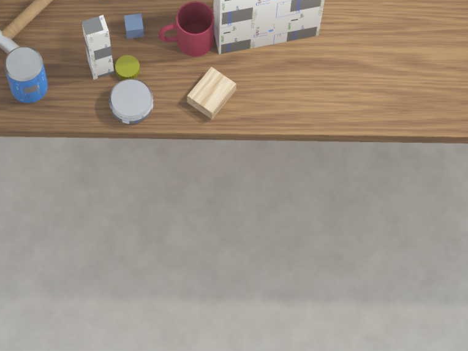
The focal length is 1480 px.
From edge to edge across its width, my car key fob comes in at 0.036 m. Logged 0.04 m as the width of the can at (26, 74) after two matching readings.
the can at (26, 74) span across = 0.04 m
